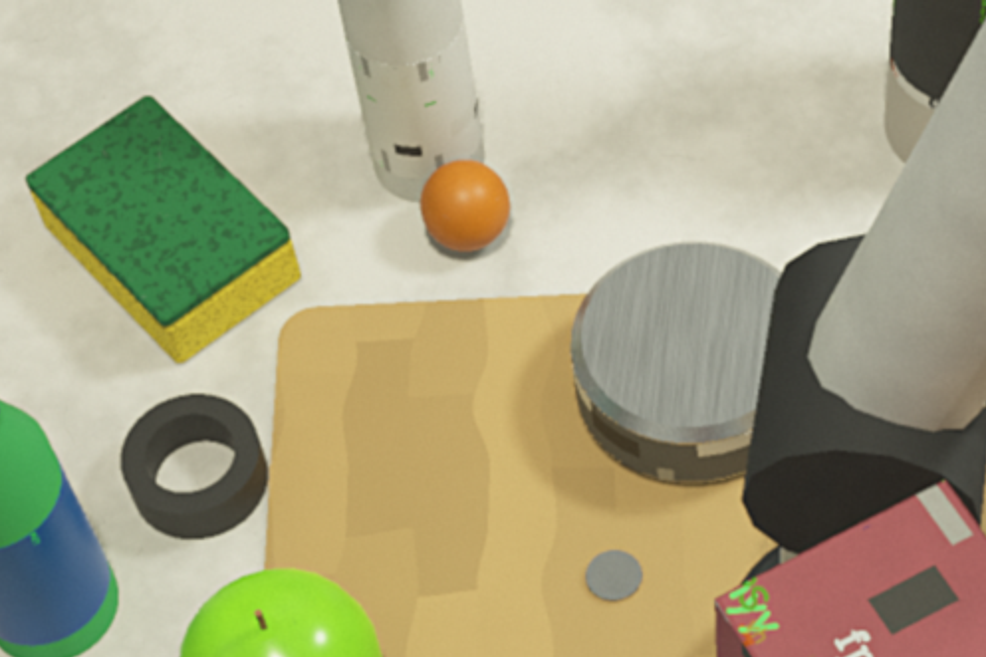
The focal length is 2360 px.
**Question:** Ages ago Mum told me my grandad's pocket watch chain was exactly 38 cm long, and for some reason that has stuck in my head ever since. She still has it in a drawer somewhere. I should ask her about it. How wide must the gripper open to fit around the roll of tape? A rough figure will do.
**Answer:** About 5 cm.

